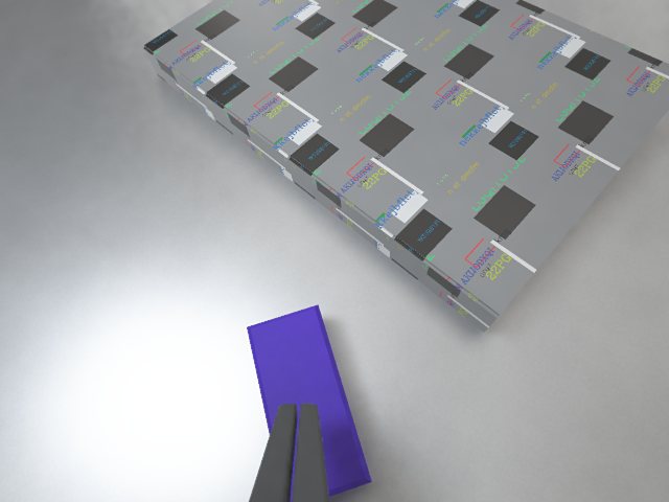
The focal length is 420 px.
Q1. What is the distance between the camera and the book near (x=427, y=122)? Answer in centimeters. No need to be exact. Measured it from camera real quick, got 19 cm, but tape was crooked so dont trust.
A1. Roughly 16 cm.

